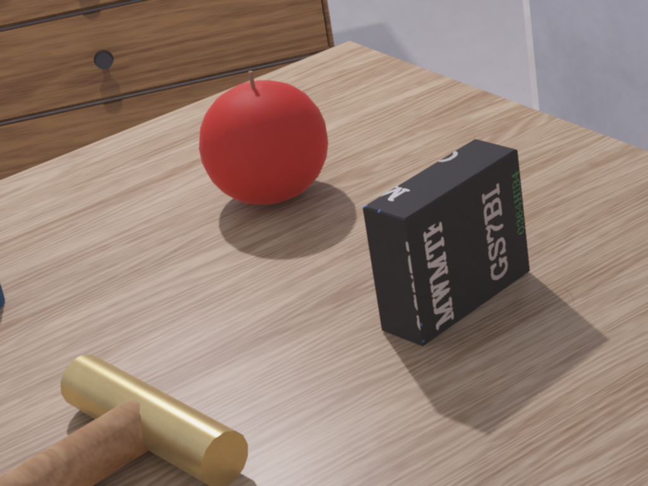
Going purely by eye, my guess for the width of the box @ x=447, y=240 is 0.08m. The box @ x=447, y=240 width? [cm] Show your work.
Depth ~ 78.3 cm
Endpoints: (375, 287), (522, 198)
Span in the image = sqrt((522 - 375)**2 + (287 - 198)**2) = 172 px
Focal length ~ 1560 px
Real span = depth * span in the image / focal length = 78.3 * 172 / 1560 = 8.6 cm
